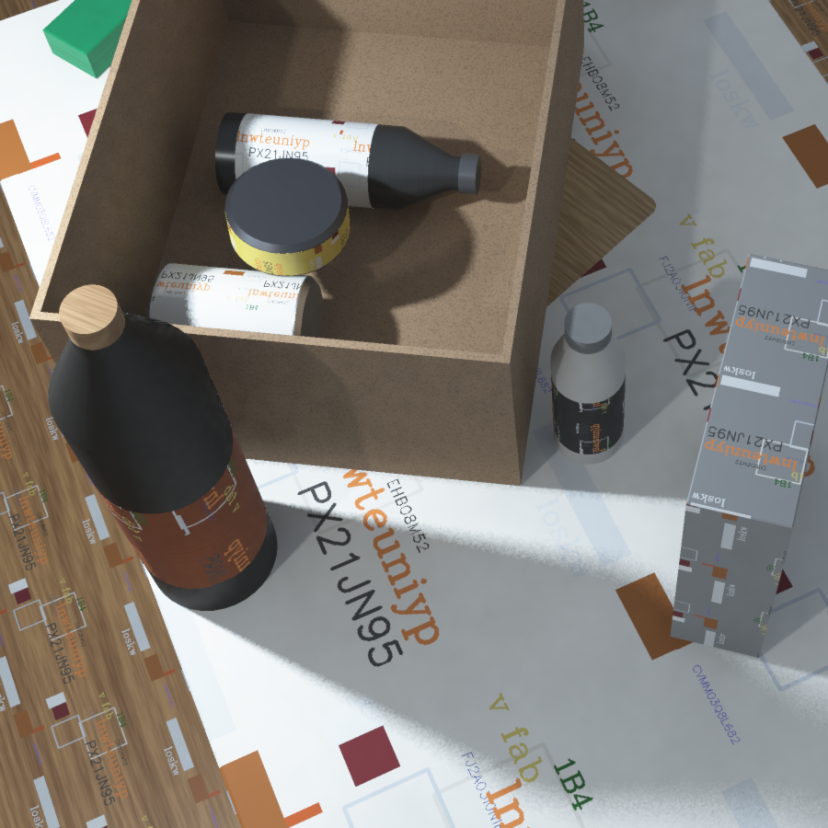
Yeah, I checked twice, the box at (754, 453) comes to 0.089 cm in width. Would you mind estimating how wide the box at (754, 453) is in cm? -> About 5.9 cm, going by the photo. Is 0.089 cm a typo?
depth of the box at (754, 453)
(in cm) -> approximately 89.6 cm
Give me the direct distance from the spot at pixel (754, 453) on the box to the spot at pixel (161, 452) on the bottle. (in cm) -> approximately 32.9 cm
